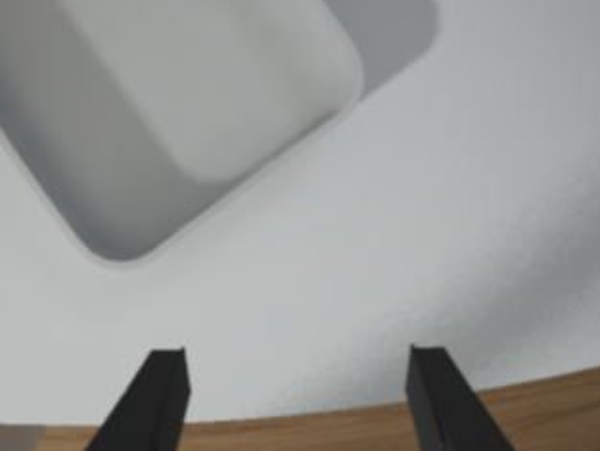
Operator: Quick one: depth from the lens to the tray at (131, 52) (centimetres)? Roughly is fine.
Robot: 26cm.
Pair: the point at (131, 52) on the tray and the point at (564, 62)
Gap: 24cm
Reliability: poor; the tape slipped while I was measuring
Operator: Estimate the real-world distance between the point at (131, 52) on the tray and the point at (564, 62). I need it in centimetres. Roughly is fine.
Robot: ~26cm
